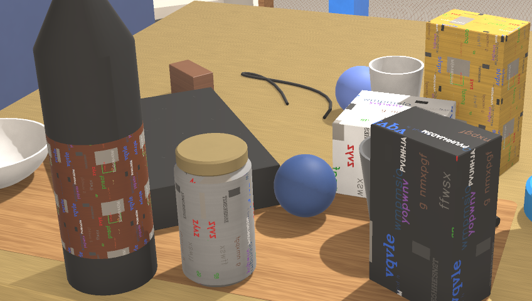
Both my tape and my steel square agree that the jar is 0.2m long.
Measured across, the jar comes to 0.1m.
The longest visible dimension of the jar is 0.2m.
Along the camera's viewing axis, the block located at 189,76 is 1.78m out.
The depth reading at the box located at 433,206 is 1.1m.
